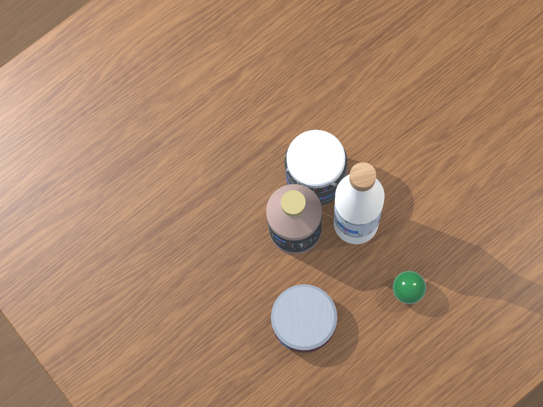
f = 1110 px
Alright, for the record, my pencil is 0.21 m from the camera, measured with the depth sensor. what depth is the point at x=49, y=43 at ~1.56 m
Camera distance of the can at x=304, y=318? ~1.42 m
